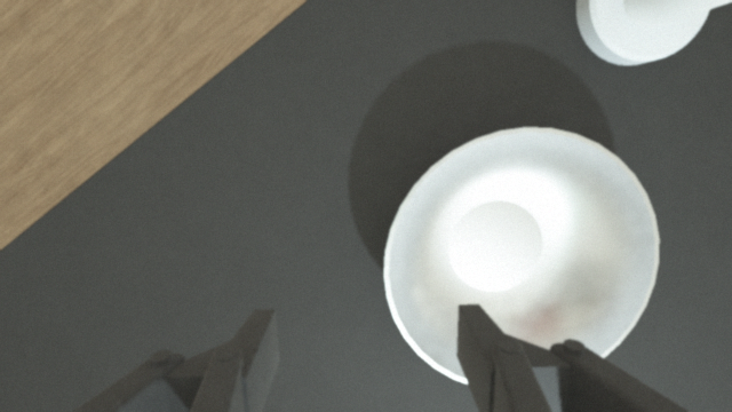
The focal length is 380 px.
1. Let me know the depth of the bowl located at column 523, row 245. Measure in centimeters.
32.1
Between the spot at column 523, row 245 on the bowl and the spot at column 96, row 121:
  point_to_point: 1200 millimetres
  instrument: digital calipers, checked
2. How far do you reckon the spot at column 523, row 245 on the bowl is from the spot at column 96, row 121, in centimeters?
120
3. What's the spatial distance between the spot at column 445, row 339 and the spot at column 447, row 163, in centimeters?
14.6
